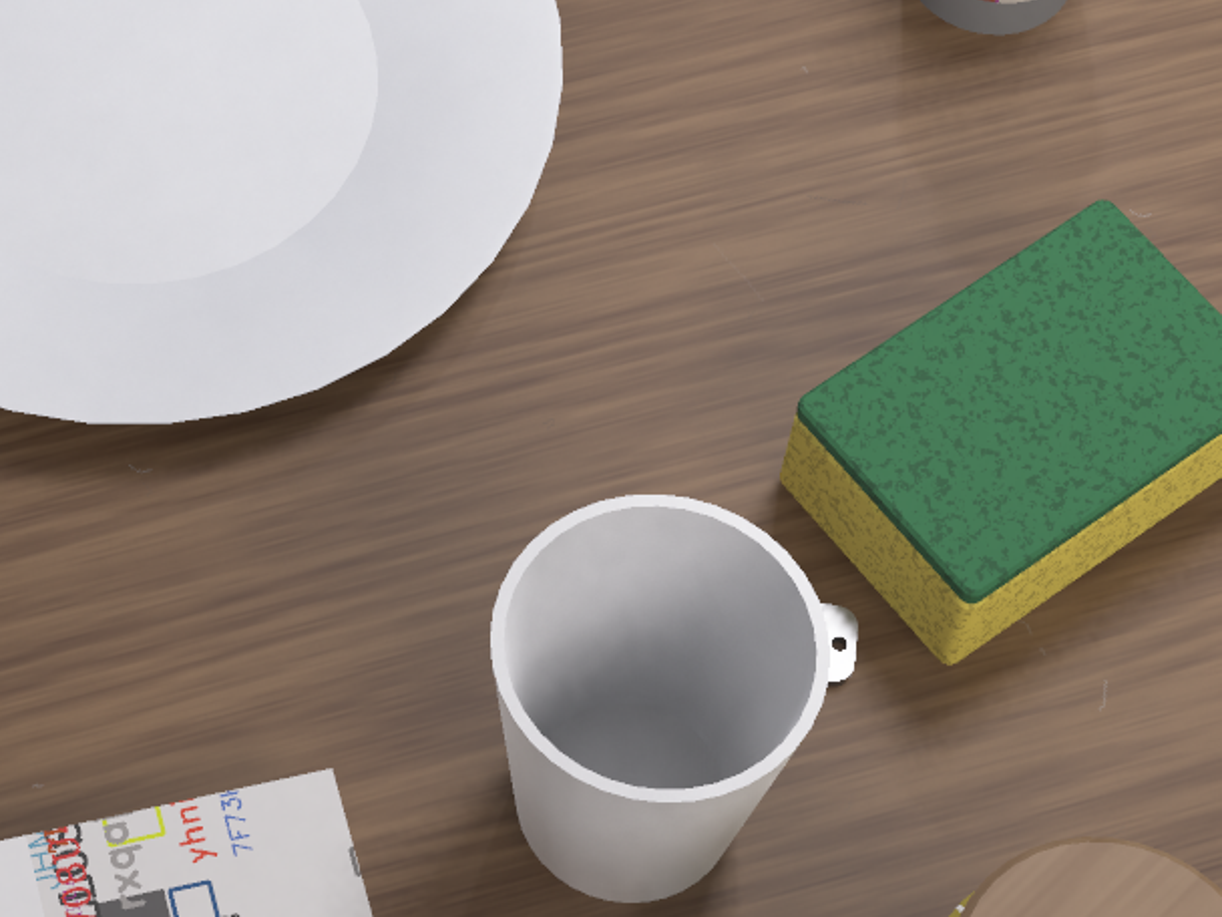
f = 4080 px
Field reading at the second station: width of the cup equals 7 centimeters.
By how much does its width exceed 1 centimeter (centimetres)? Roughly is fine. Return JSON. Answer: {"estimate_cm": 6}
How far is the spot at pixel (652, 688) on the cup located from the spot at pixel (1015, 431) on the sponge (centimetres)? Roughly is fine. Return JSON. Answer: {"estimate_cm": 10}
